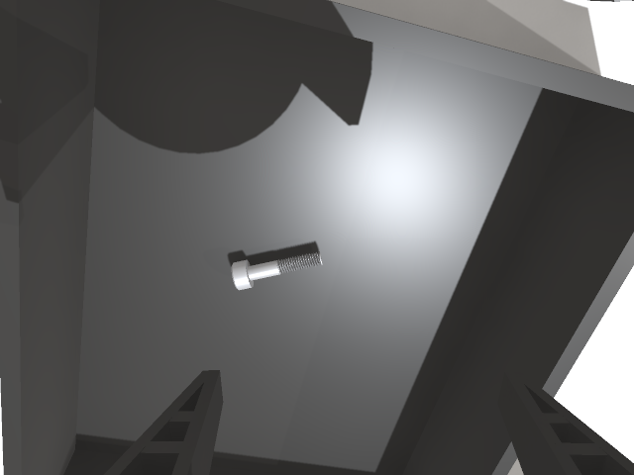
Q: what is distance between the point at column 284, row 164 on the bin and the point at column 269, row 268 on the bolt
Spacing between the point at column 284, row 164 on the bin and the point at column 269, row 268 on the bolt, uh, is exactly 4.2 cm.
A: 4.2 cm
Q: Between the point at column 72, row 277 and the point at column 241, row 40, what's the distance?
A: 10.9 cm
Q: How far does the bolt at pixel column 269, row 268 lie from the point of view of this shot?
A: 20 cm
